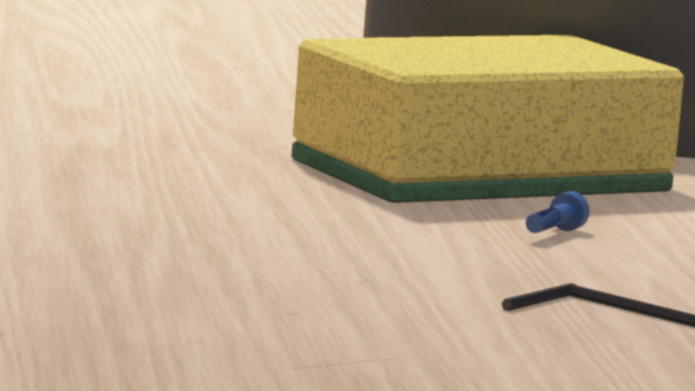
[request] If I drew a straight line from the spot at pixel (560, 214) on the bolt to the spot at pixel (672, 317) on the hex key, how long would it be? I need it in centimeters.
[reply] 9.8
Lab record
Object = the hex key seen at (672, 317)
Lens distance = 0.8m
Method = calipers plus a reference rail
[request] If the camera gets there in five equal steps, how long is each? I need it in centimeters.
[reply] 16
